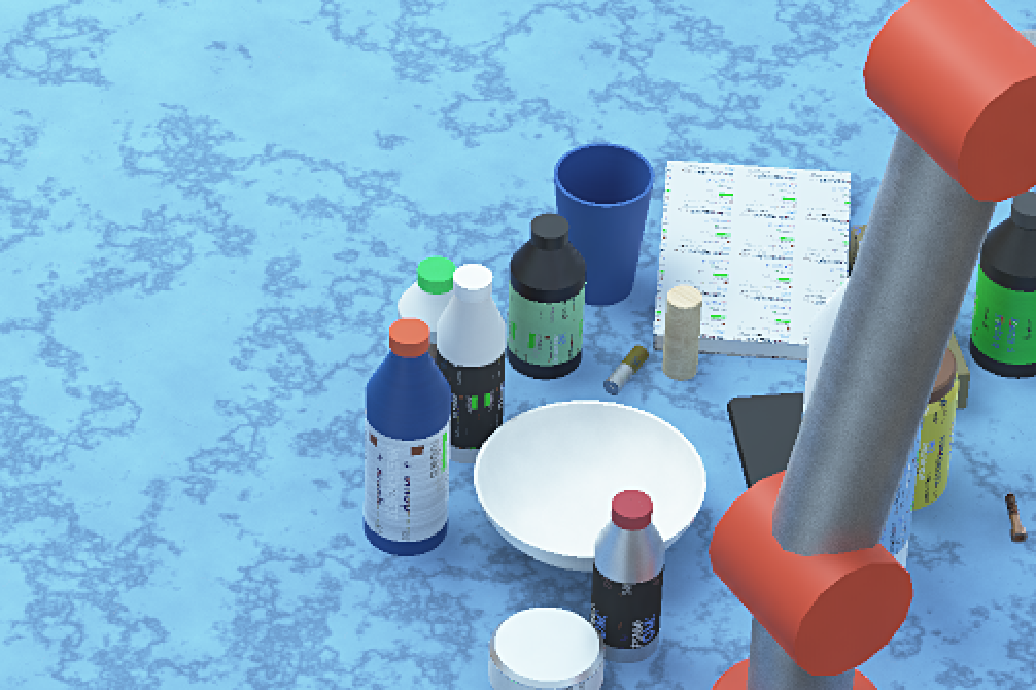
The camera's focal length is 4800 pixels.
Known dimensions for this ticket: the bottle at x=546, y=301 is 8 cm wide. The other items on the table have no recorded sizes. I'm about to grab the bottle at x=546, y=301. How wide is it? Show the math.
Real size ≈ 8.0 cm (given)
No estimate is needed, so the answer is 8.0 cm.
